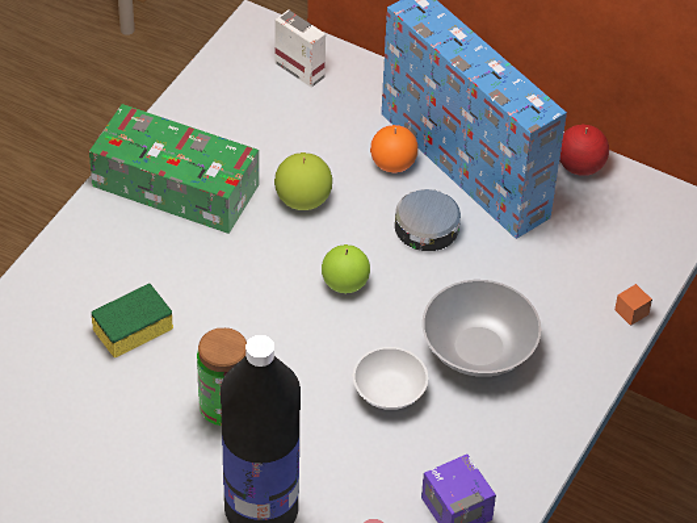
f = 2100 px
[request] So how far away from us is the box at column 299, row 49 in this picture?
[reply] 2.89 metres
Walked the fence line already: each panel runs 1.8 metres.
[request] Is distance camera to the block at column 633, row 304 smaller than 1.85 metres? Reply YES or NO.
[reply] NO
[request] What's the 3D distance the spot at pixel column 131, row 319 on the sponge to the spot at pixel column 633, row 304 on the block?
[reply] 0.63 metres
